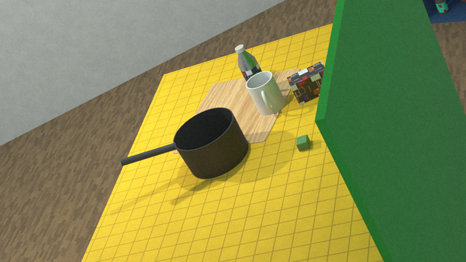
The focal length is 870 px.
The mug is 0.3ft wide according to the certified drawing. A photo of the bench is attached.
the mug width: 0.3ft
